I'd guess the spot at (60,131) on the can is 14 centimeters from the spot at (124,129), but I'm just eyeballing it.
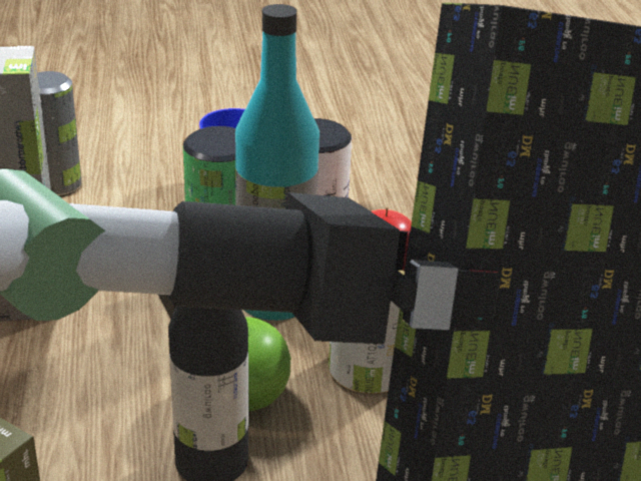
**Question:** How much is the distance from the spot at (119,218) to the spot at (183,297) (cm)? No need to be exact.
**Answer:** around 5 centimeters

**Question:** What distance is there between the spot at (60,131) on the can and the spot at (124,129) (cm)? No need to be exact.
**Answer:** around 19 centimeters

